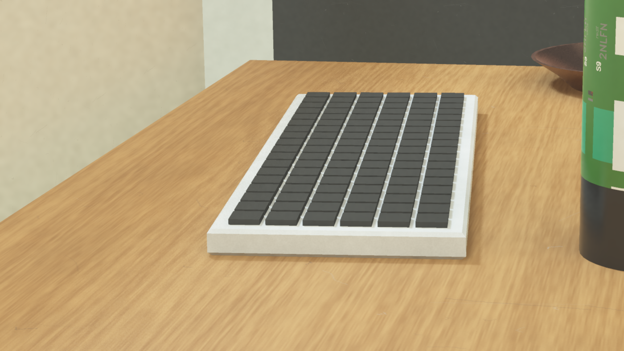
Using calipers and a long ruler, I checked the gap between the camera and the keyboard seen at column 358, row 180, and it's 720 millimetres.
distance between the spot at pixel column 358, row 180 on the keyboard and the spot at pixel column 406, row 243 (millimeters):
80
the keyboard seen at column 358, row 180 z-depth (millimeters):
720
